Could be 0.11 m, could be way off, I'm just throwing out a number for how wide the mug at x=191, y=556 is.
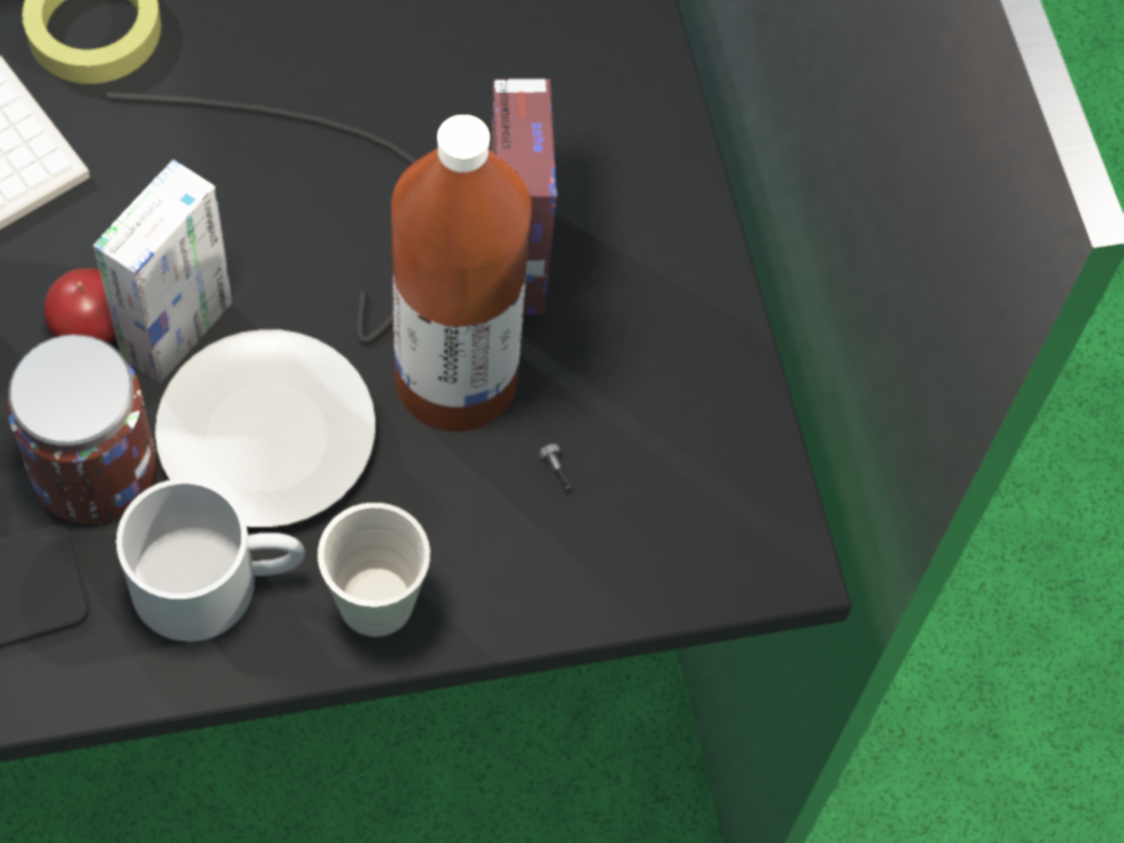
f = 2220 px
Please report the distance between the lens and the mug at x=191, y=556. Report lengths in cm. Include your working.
Real size ≈ 9.4 cm
Edges: (134, 607), (240, 510)
Size in the image = sqrt((240 - 134)^2 + (607 - 510)^2) = 144 px
Distance from the camera = focal length * real size / size in the image = 2220 * 9.4 / 144 = 144.9 cm
